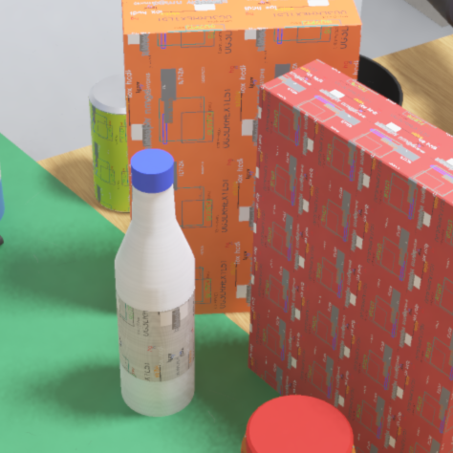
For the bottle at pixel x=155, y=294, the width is 6 centimeters.
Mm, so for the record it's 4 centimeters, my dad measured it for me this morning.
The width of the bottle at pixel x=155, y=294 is 4 centimeters.
